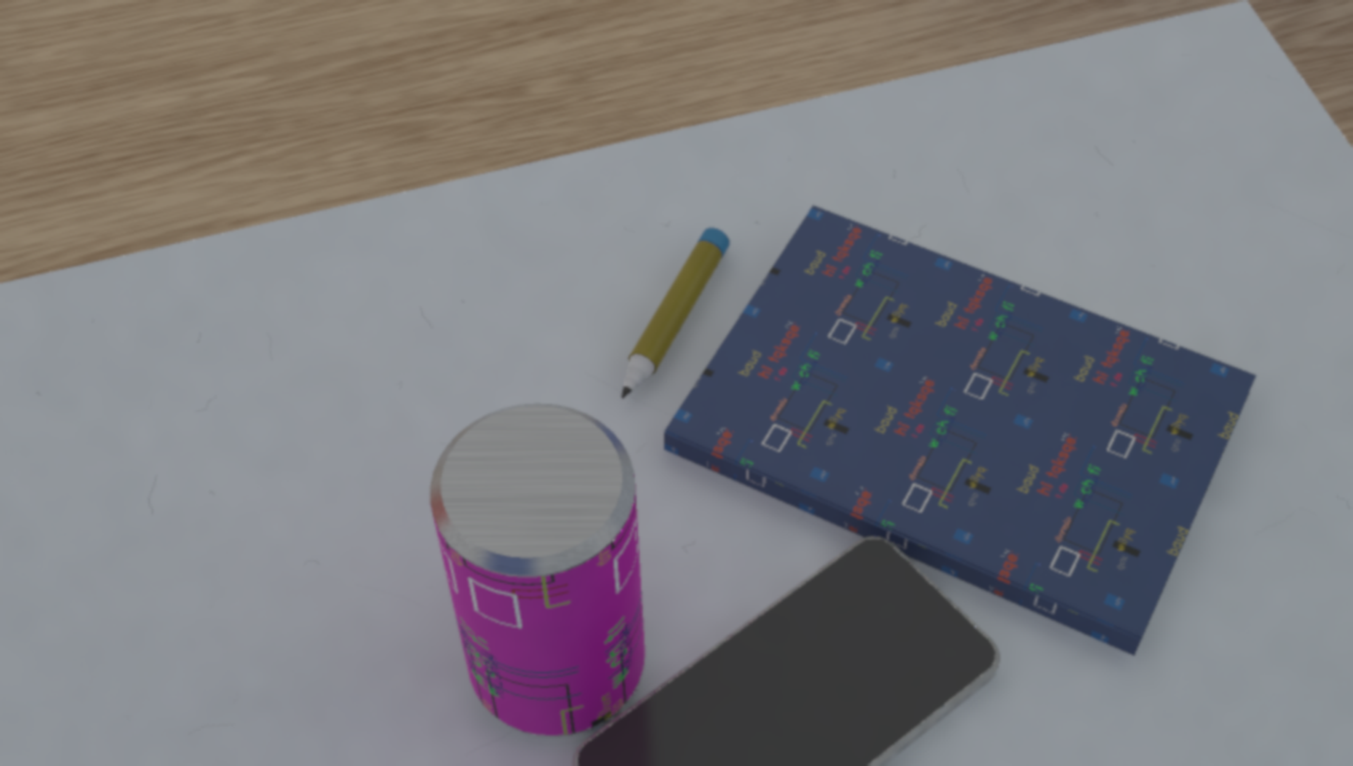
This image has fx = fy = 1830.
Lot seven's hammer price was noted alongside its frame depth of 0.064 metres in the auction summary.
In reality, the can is 0.063 metres wide.
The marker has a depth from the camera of 0.767 metres.
